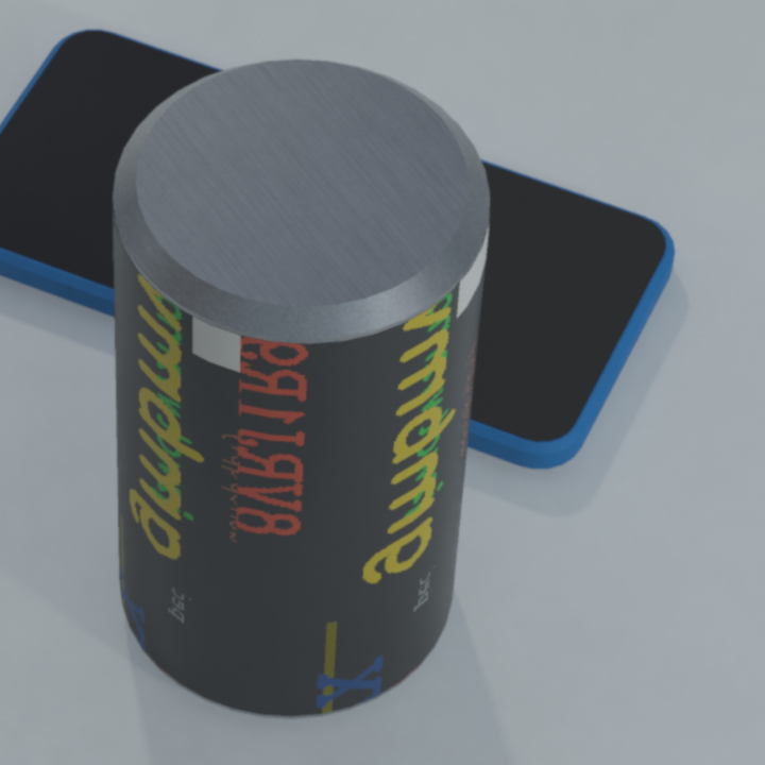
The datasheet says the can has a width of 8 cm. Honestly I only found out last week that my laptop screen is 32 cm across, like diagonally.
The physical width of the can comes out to 8 cm.
